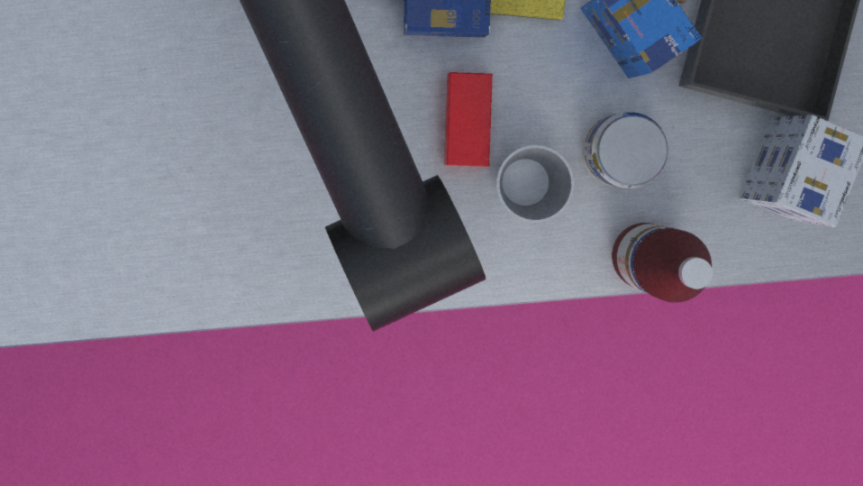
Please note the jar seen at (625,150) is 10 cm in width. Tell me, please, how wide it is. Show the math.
Real size ≈ 10.0 cm (your figure)
Answer: 10.0 cm
